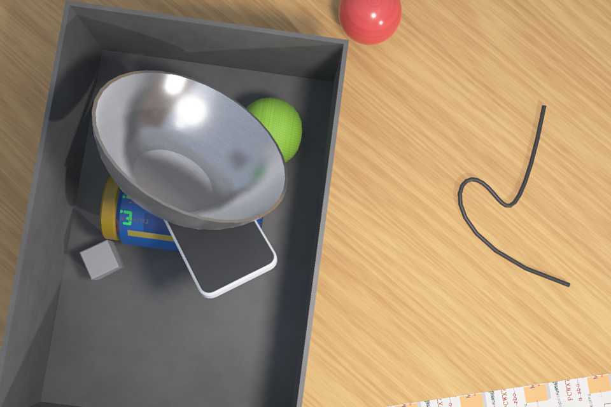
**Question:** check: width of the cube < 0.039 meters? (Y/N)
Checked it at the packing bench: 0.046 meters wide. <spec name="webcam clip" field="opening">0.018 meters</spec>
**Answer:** N

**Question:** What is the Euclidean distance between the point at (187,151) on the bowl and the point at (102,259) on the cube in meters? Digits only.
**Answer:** 0.201

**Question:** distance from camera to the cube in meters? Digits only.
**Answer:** 0.954

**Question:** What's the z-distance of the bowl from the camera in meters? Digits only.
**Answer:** 0.902

